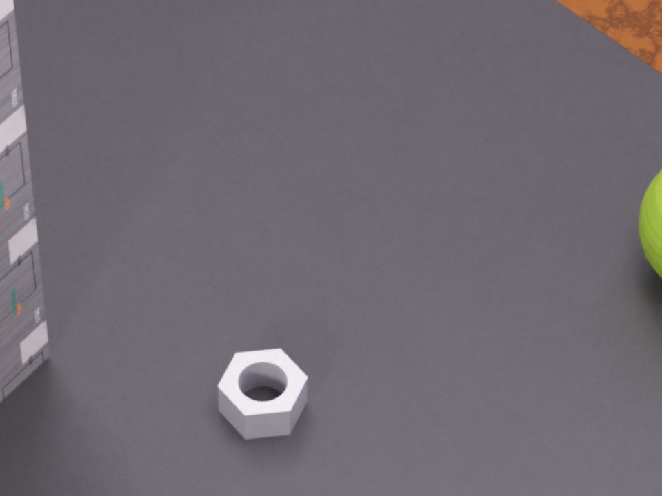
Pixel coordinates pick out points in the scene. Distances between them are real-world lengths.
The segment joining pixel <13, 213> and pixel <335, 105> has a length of 1 foot.
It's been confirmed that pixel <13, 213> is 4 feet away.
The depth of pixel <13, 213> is 4 feet.
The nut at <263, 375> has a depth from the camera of 4 feet.
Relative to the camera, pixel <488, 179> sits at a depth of 5 feet.
